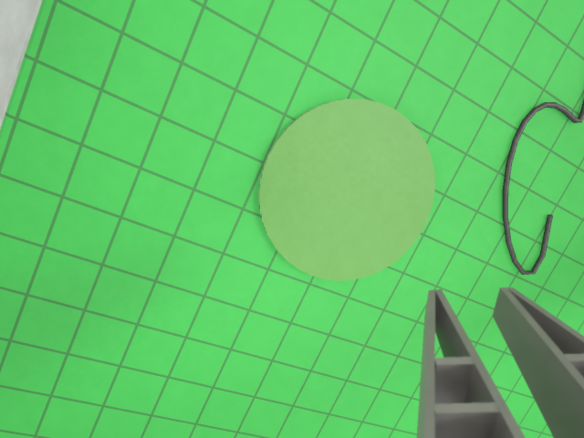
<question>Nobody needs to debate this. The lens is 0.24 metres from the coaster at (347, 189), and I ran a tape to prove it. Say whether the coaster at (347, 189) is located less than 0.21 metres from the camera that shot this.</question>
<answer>no</answer>
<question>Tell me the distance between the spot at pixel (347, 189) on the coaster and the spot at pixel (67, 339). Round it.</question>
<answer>0.2 metres</answer>
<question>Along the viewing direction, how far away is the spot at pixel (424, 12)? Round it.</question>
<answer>0.23 metres</answer>
